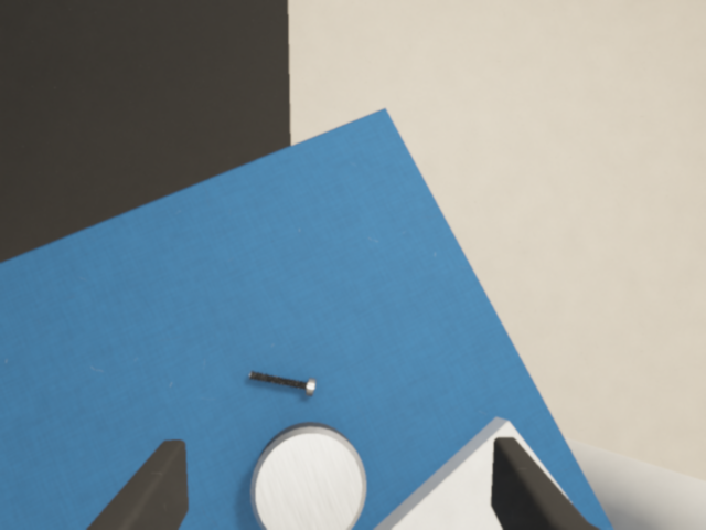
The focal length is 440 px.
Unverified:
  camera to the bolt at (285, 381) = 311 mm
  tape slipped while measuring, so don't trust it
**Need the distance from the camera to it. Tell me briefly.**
Estimated at 357 mm.

